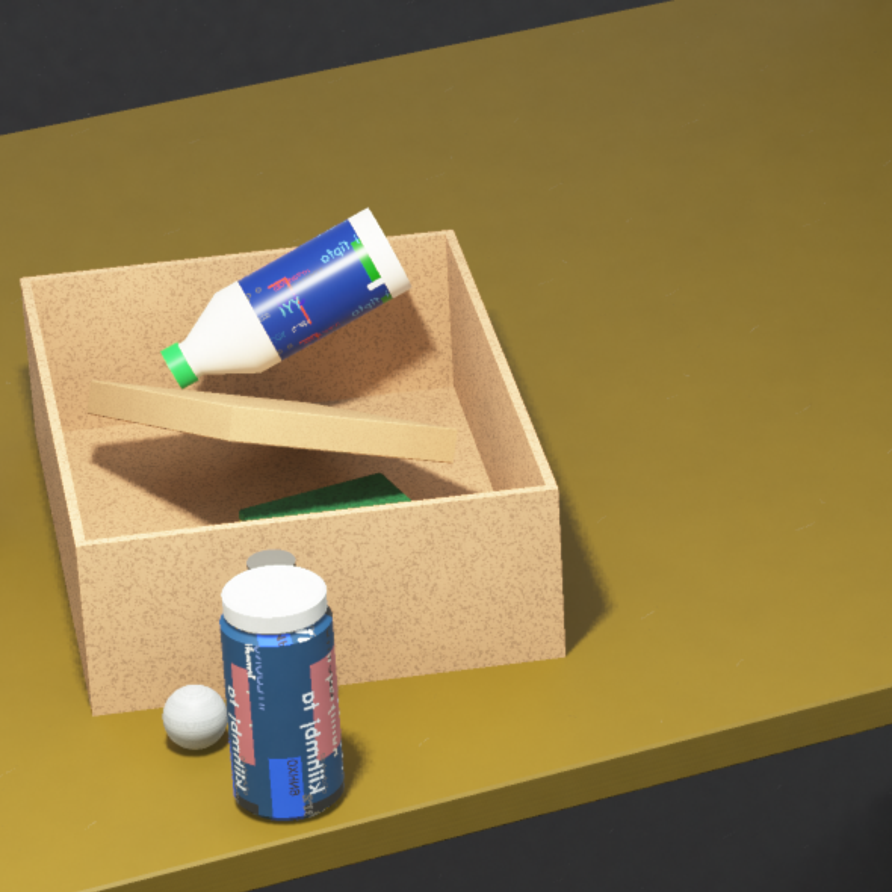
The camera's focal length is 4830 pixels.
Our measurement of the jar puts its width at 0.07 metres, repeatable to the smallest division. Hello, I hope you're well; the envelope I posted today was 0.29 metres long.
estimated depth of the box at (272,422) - 3.32 metres.
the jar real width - 0.07 metres.
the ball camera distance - 3.16 metres.
